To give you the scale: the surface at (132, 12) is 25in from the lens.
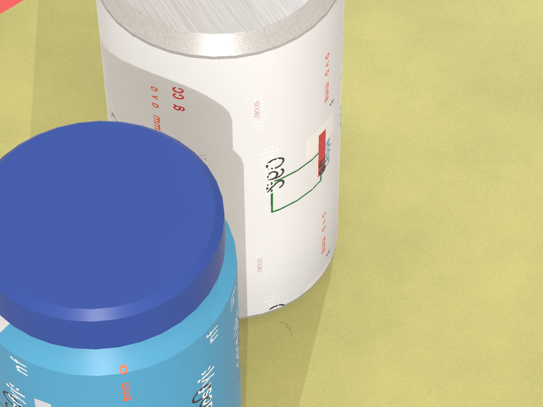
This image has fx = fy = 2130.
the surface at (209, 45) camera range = 25in.
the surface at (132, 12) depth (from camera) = 25in.
